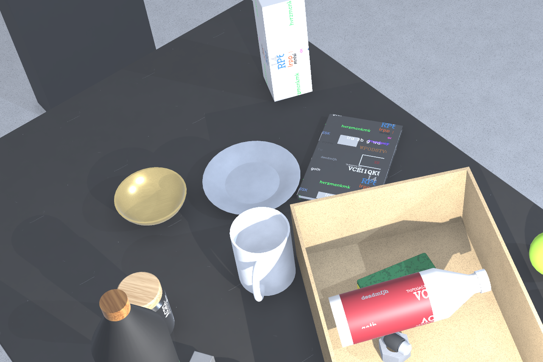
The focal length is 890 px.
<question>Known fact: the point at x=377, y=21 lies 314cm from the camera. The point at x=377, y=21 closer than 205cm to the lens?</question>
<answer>No.</answer>
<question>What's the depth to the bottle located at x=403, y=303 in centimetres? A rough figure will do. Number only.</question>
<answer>114</answer>
